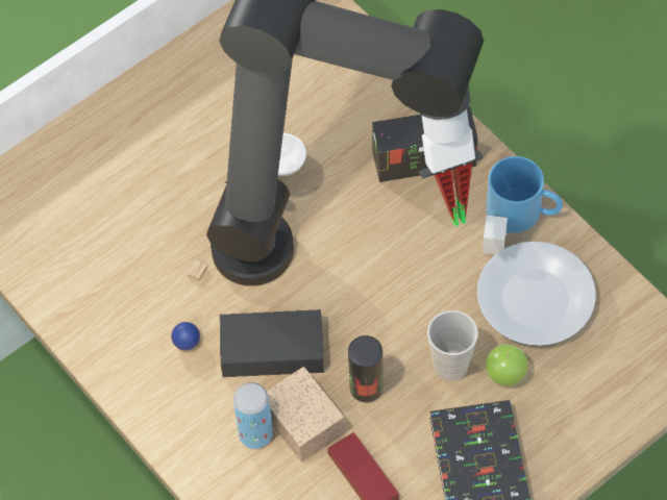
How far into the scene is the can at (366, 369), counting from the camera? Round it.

about 3.1 m

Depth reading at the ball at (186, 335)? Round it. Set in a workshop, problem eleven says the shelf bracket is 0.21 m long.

about 3.3 m

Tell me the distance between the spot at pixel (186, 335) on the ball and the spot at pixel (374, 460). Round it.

about 0.4 m

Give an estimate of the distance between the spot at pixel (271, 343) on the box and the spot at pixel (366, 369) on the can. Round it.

about 0.2 m

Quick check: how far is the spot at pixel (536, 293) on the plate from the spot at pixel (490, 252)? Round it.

about 0.1 m

